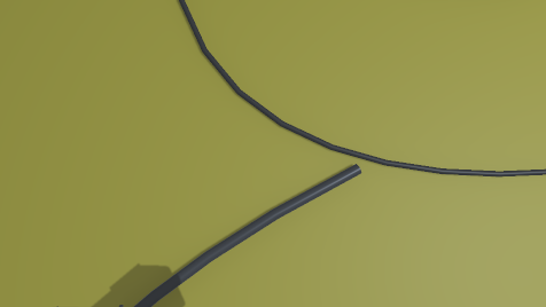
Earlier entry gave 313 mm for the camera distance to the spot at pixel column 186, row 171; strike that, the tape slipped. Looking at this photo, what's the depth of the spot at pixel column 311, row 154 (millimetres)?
I'd say 283 mm.

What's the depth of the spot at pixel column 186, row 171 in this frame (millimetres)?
Roughly 277 mm.

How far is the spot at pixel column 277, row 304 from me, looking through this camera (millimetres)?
I'd estimate 266 mm.

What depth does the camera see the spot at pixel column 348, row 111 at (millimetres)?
About 289 mm.

